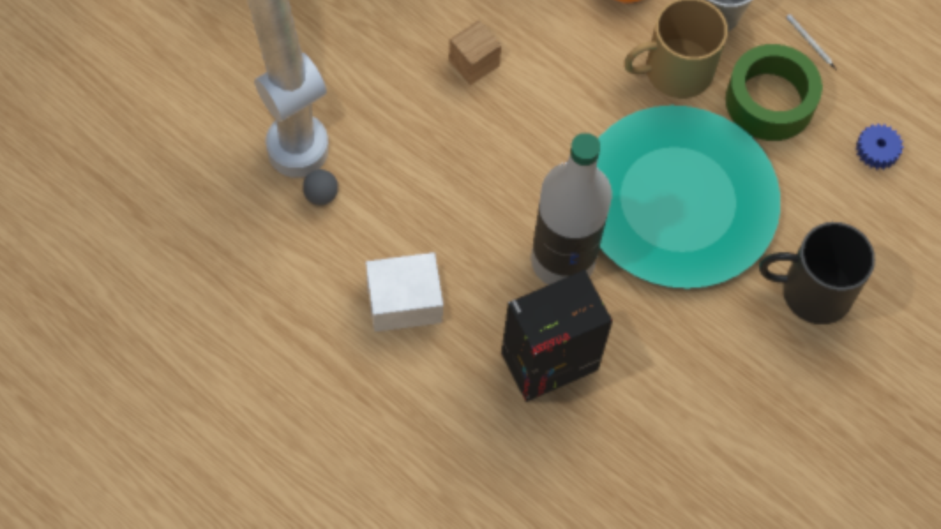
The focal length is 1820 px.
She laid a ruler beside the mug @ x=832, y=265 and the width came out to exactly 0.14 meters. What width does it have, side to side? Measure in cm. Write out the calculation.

Physical size = 14.0 cm (given)
So the width is 14.0 cm.
